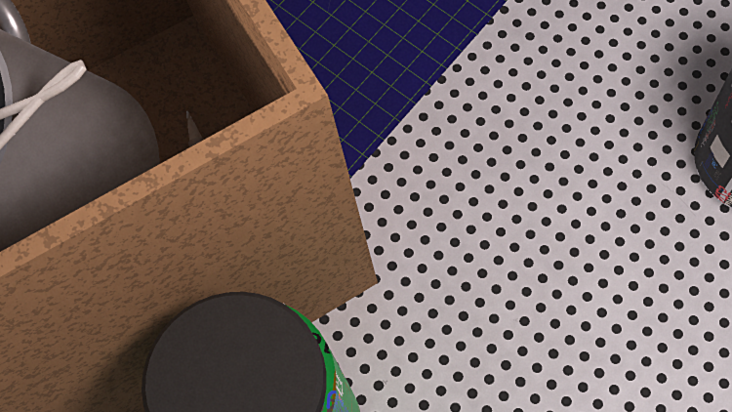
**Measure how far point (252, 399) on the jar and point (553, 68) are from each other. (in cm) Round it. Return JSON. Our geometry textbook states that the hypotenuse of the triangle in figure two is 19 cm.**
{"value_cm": 29}

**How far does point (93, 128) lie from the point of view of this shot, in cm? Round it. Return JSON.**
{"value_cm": 43}

